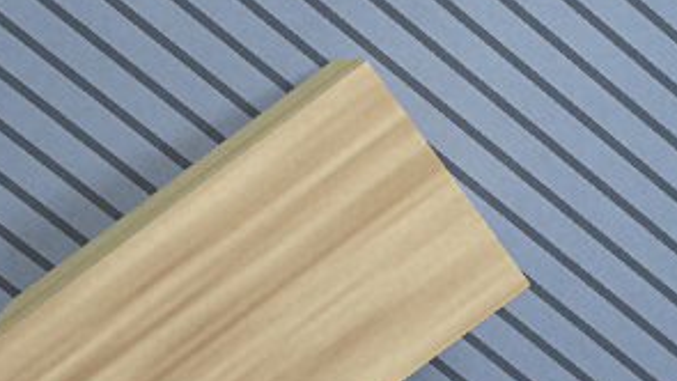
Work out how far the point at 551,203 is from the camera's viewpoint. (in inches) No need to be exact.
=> 10
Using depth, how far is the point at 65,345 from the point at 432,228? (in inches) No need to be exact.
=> 3
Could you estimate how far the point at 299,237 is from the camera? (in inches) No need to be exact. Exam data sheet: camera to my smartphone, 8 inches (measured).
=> 7
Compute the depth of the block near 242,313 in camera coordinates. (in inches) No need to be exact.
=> 7
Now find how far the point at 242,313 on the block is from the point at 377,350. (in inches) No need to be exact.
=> 1
